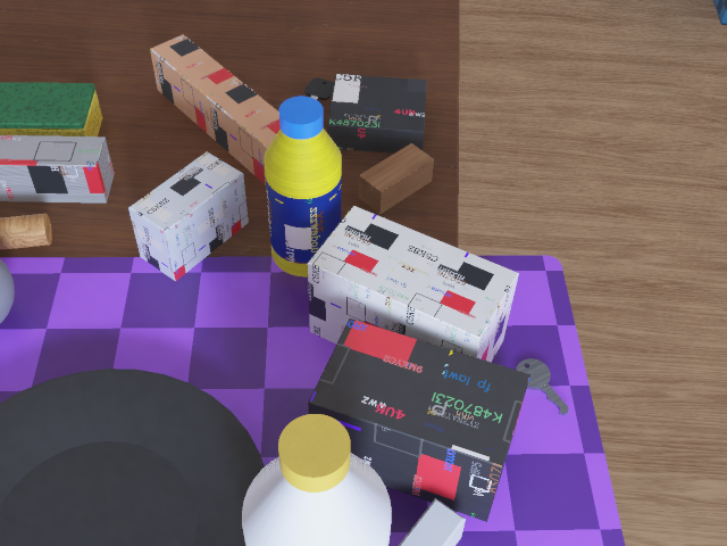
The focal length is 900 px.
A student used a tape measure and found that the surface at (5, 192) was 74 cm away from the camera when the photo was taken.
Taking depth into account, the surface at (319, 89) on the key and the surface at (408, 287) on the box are 32.4 cm apart.
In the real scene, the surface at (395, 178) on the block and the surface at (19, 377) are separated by 32.6 cm, point to point.
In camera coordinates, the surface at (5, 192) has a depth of 74 cm.
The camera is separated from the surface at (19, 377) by 63.4 cm.
